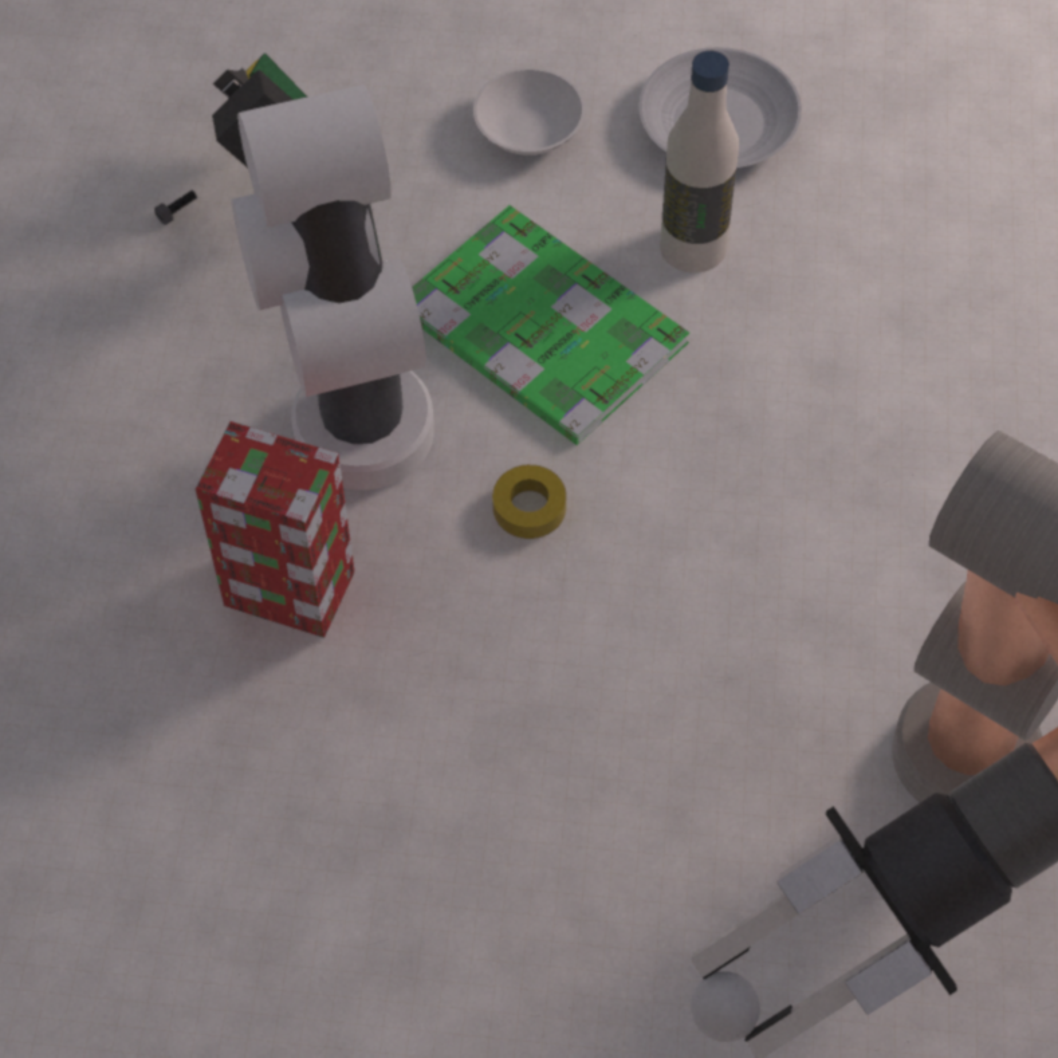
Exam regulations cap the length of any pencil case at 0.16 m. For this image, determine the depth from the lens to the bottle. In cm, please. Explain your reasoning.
True size ~ 5.8 cm
Edges: (667, 159), (736, 164)
Size in pixels = sqrt((736 - 667)**2 + (164 - 159)**2) = 69 px
Focal length ~ 2190 px
Distance from the camera = focal length * true size / size in pixels = 2190 * 5.8 / 69 = 184.1 cm
